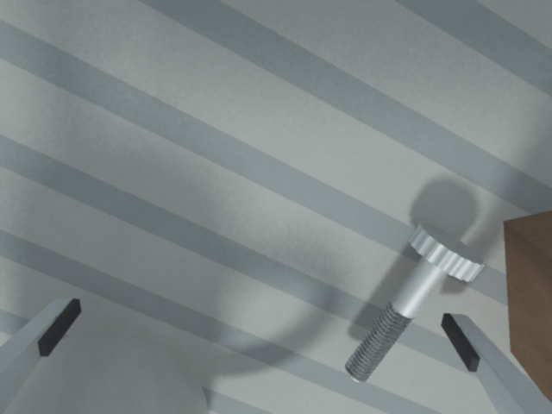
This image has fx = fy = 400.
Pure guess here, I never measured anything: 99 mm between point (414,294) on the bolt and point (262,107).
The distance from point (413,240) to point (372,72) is 45 mm.
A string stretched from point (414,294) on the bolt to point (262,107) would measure 65 mm.
